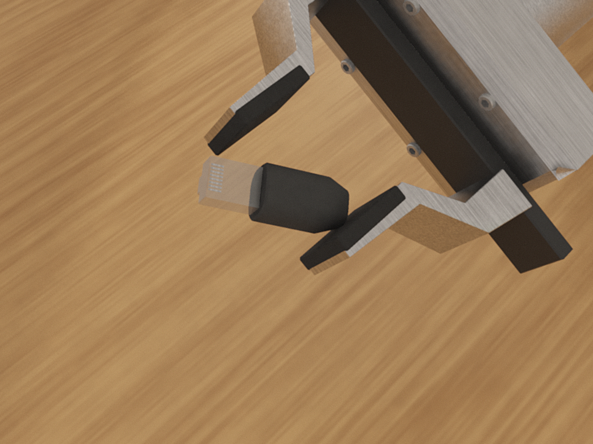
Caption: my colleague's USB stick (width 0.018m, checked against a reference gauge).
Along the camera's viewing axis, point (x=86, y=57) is 0.449m out.
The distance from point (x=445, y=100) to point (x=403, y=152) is 0.137m.
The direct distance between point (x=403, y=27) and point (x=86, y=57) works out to 0.236m.
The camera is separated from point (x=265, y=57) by 0.261m.
